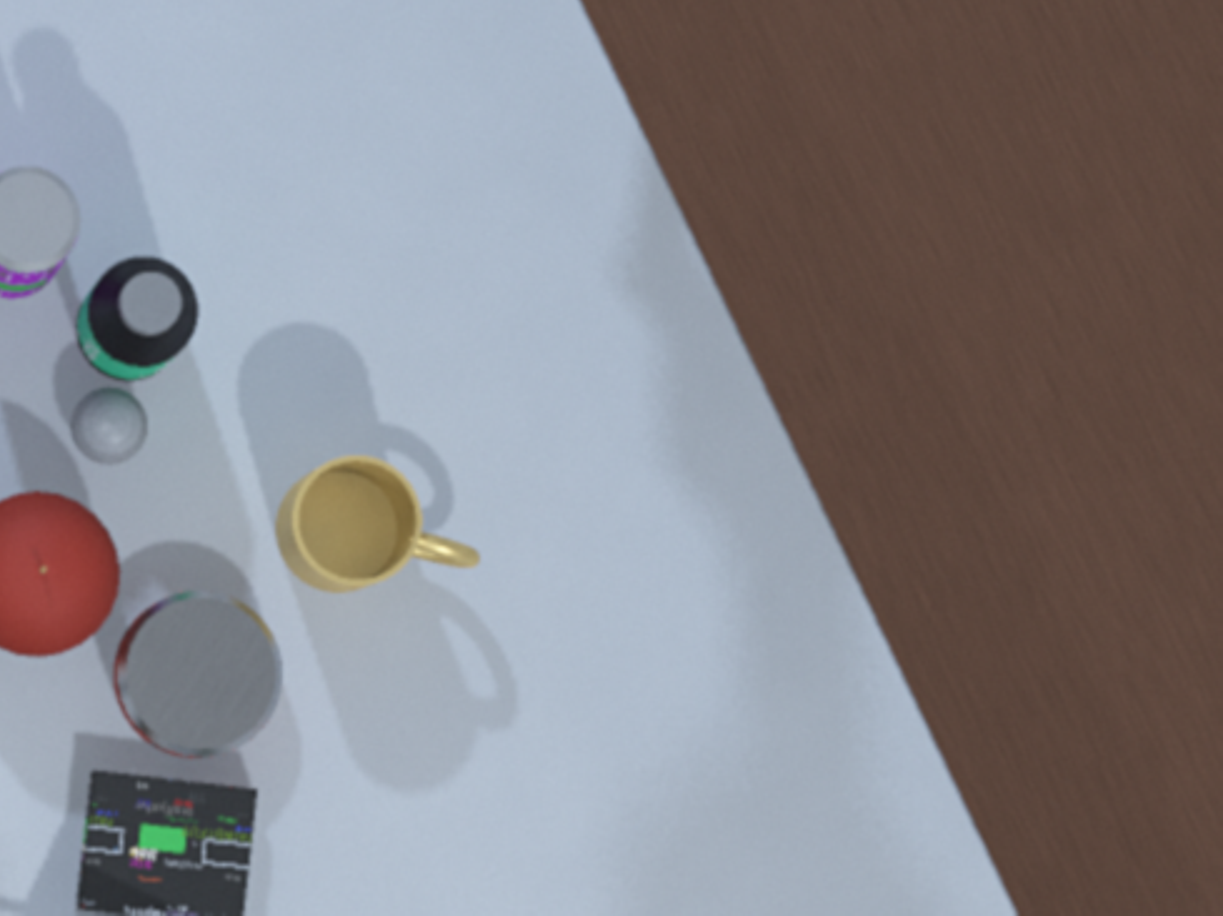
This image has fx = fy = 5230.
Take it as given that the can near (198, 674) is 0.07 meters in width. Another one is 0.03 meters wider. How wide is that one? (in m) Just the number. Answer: 0.1
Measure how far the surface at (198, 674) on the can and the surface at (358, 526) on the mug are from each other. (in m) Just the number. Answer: 0.1
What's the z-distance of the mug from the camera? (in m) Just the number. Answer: 2.22
